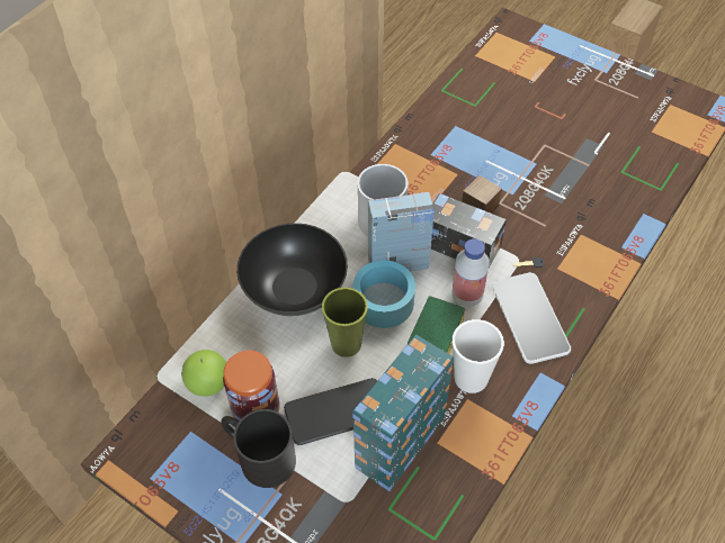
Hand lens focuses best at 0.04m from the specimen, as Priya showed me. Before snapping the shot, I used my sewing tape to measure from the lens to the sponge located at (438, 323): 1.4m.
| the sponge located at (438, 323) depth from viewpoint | 1.4m |
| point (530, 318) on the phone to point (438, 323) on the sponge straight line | 0.16m |
